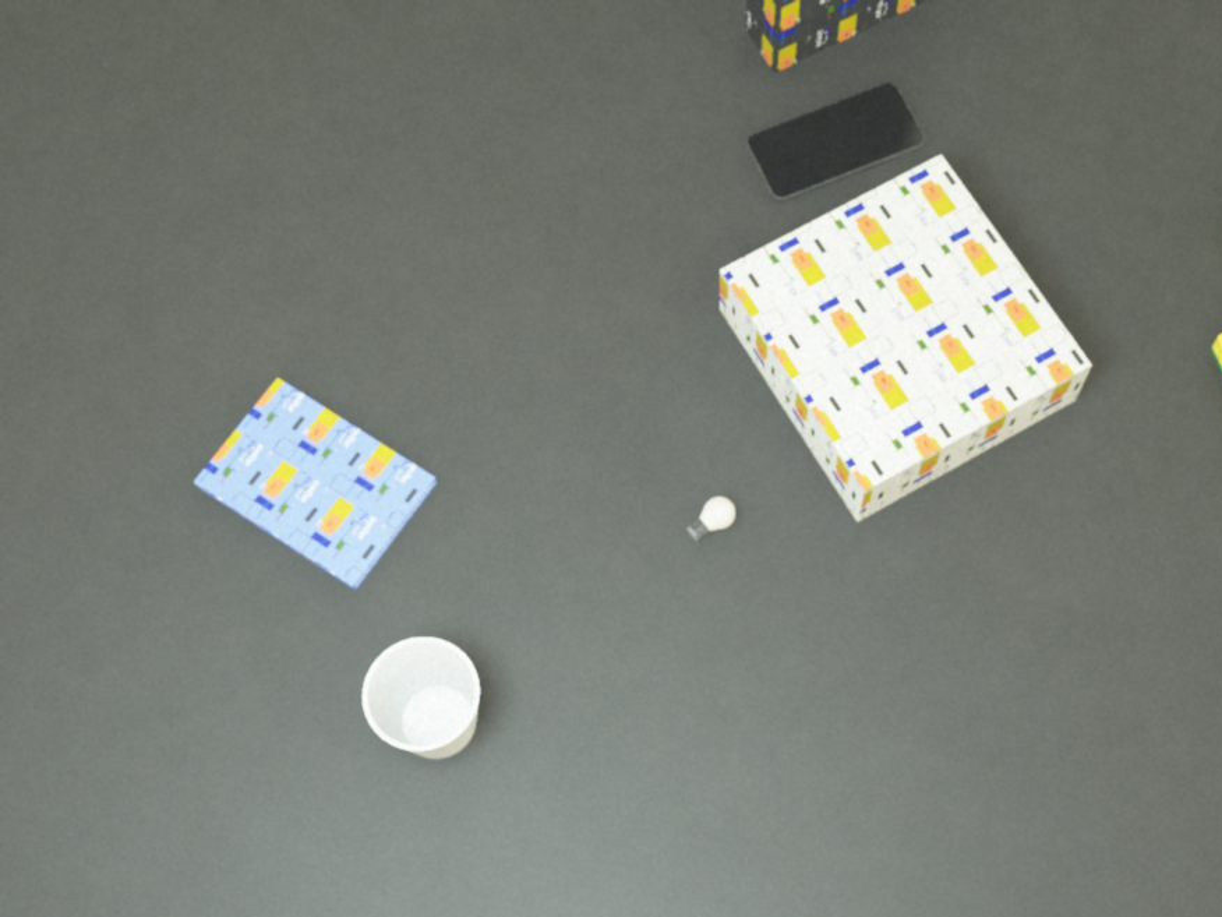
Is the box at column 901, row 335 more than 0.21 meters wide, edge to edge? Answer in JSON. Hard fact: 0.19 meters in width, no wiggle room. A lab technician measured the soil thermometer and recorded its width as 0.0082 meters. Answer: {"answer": false}
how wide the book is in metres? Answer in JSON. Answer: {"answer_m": 0.09}
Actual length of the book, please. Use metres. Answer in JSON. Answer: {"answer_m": 0.14}
